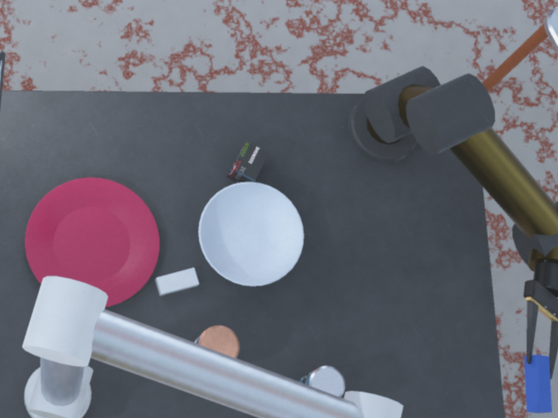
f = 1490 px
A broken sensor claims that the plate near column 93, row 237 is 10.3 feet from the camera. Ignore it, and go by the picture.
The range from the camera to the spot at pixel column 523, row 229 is 9.2 feet.
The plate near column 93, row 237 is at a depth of 9 feet.
